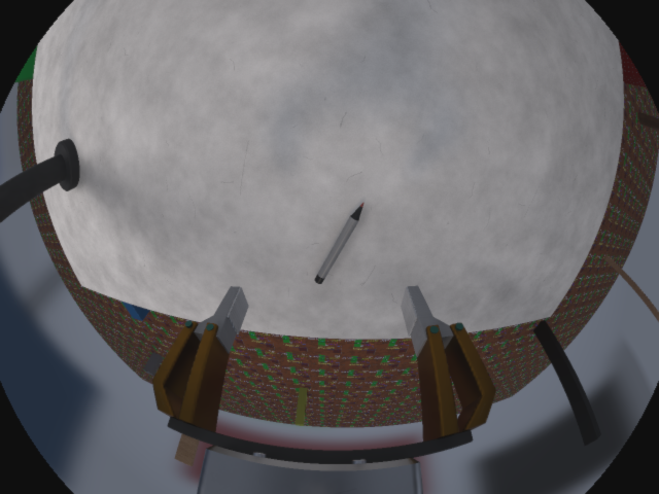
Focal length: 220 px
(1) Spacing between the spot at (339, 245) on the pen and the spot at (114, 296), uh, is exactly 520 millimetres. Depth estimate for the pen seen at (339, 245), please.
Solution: approx. 219 millimetres
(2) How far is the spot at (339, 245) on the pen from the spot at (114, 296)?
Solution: 520 millimetres
